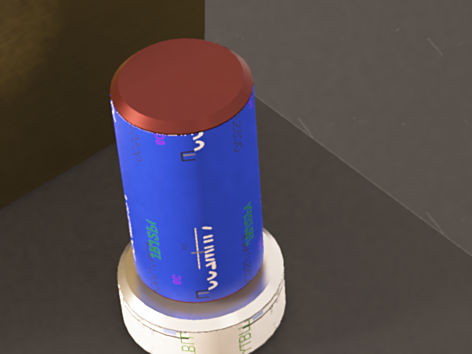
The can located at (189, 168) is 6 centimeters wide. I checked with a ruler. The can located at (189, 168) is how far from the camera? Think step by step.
Physical span = 6.0 cm (your figure)
Edges: (123, 176), (258, 164)
Apparent span = √((258 − 123)² + (176 − 164)²) = 136 px
Focal length ≈ 1640 px
Distance = focal length × physical span / apparent span = 1640 × 6.0 / 136 = 72.4 cm
